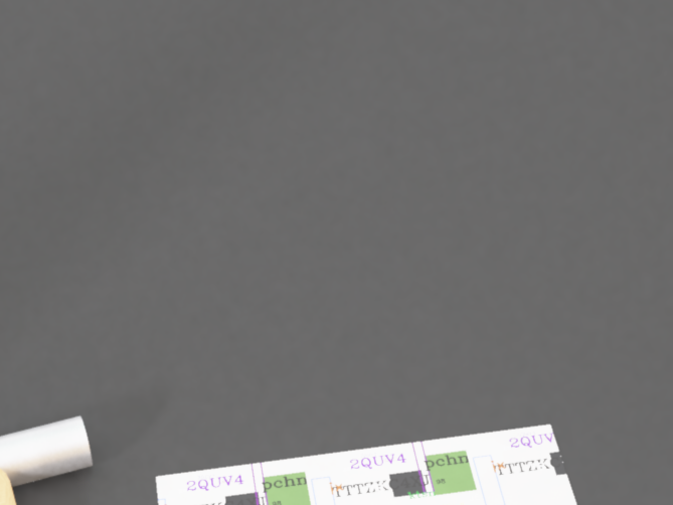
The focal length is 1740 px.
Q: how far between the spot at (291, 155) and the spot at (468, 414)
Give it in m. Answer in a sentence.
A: They're about 0.245 m apart.
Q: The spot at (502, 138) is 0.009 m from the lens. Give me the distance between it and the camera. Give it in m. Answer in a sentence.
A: About 1.107 m, going by the photo. Is 0.009 m a typo?
